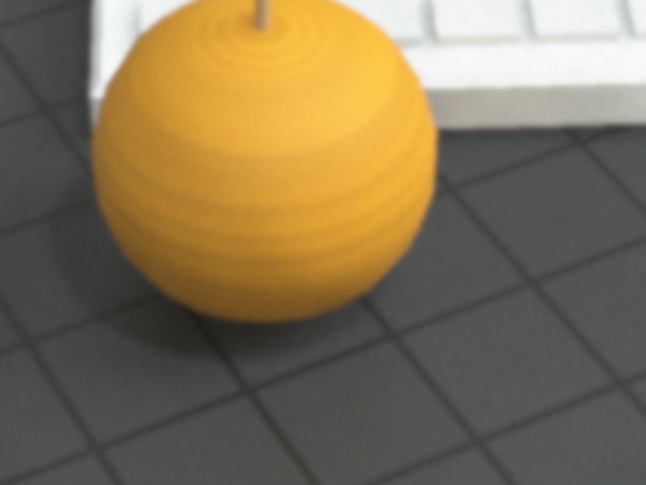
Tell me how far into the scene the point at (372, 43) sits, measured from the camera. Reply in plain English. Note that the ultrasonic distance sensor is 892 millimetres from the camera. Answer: Relative to the camera, the point at (372, 43) sits at a depth of 408 millimetres.
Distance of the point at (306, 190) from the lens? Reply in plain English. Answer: Measured from the camera, the point at (306, 190) is 393 millimetres away.
